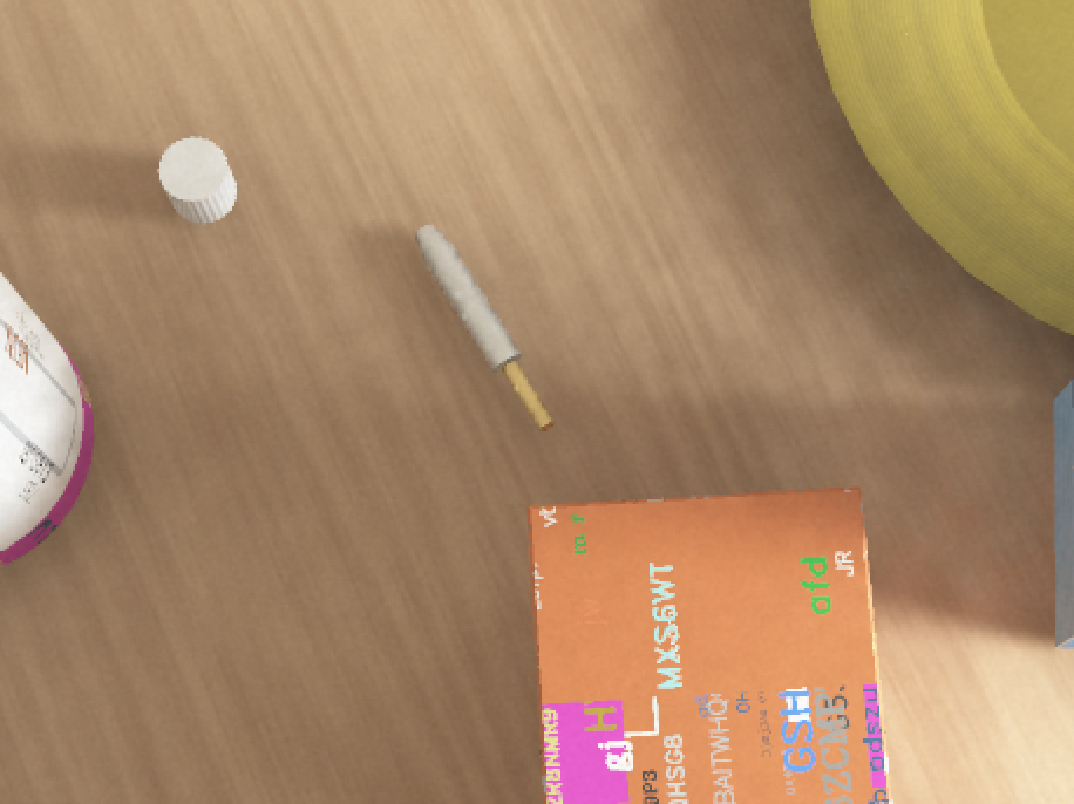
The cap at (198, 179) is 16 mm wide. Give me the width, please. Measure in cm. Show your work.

Actual span ≈ 1.6 cm (given)
There's nothing to calculate: the width is 1.6 cm.
